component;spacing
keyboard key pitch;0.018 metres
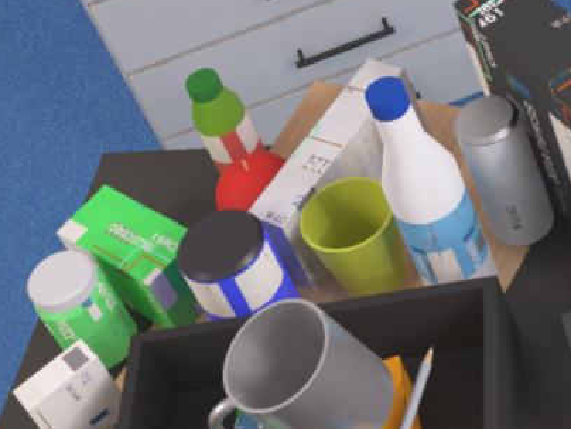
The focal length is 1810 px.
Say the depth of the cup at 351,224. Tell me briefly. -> The depth of the cup at 351,224 is 1.52 metres.
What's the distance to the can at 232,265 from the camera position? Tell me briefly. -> The camera is separated from the can at 232,265 by 1.43 metres.
